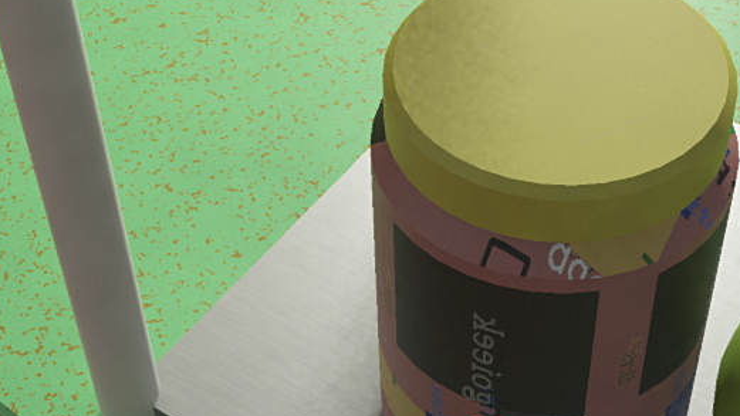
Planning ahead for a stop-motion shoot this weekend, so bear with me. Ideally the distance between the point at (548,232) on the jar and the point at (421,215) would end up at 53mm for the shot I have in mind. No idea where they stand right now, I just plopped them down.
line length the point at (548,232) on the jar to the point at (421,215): 27mm.
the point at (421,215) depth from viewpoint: 296mm.
